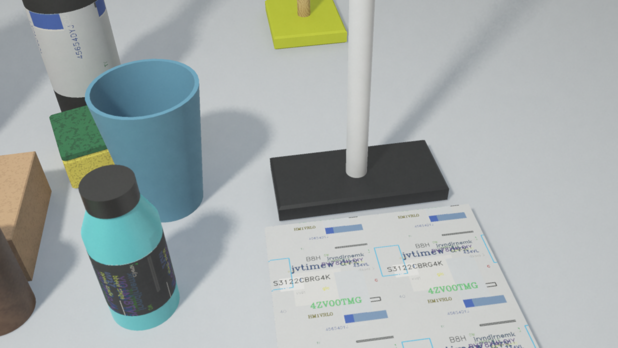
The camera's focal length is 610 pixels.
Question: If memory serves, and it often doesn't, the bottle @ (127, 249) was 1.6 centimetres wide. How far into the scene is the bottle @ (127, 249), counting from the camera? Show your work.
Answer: Real size: about 4.2 cm
Edges: (90, 259), (163, 235)
Apparent size = sqrt((163 - 90)^2 + (259 - 235)^2) = 77 px
Distance = focal length * real size / apparent size = 610 * 4.2 / 77 = 33.3 cm
